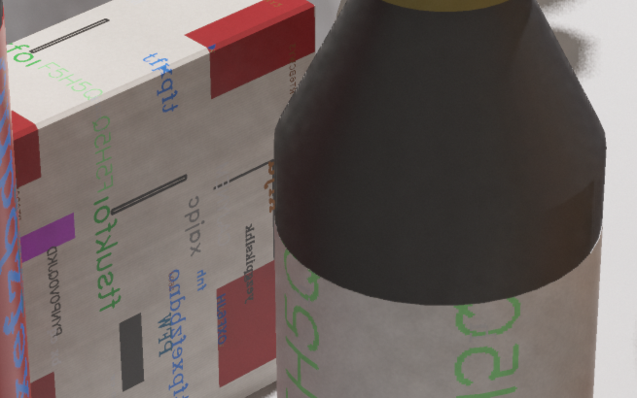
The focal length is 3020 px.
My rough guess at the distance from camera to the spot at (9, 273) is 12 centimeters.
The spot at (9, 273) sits 50.6 centimeters from the camera.
